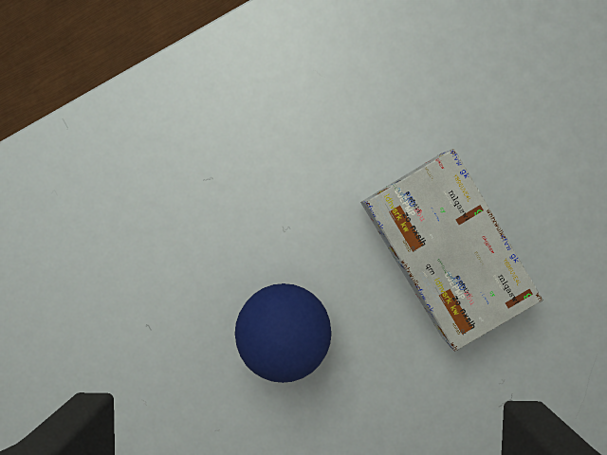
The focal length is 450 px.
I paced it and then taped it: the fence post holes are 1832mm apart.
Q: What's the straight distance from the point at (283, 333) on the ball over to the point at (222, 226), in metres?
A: 0.092
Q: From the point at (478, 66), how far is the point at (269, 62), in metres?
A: 0.137
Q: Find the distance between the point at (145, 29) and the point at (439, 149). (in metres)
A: 0.924
